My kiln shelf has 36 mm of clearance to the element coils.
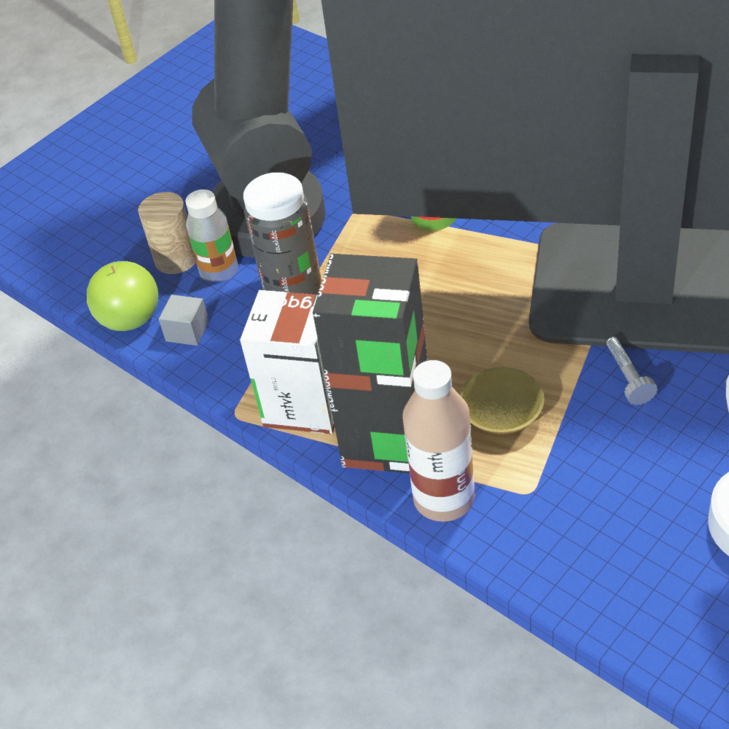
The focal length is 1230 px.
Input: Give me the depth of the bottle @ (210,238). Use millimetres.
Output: 1266
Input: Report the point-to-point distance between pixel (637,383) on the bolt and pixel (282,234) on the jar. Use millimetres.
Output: 367
